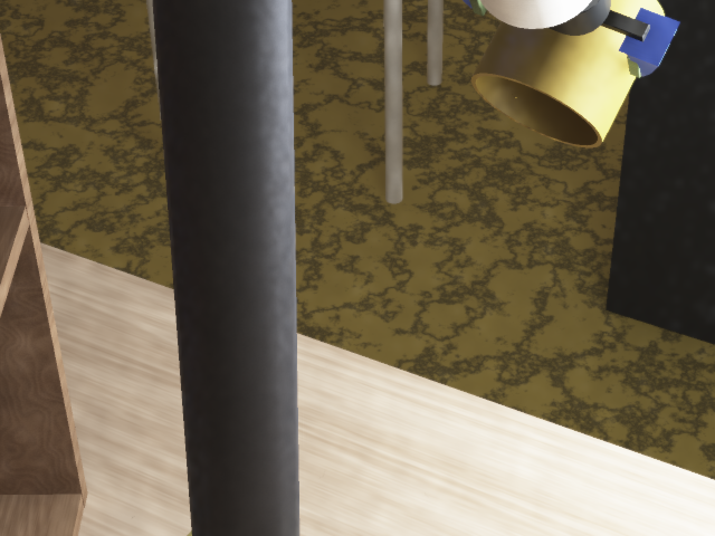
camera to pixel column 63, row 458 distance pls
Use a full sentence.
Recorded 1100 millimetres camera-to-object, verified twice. The camera sees pixel column 63, row 458 at a depth of 1100 millimetres.
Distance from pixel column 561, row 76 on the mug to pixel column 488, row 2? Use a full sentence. The vector from pixel column 561, row 76 on the mug to pixel column 488, row 2 has a length of 95 millimetres.
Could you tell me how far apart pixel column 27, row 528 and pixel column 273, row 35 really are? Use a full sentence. Going straight from pixel column 27, row 528 to pixel column 273, row 35 covers 621 millimetres.
